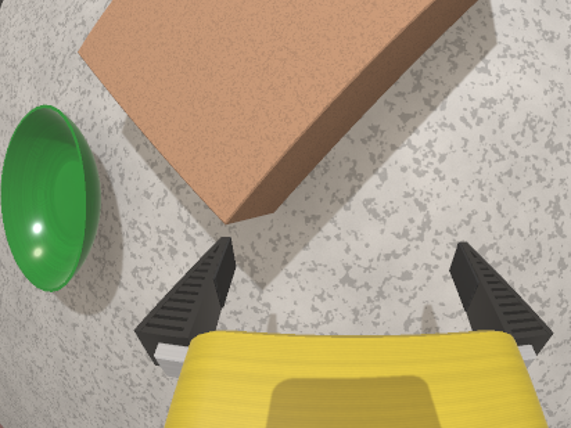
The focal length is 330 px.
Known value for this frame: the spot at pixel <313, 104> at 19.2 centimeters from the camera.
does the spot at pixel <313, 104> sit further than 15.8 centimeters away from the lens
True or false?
true
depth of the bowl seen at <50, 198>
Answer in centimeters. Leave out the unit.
40.7
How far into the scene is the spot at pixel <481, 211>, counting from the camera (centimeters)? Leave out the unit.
25.5
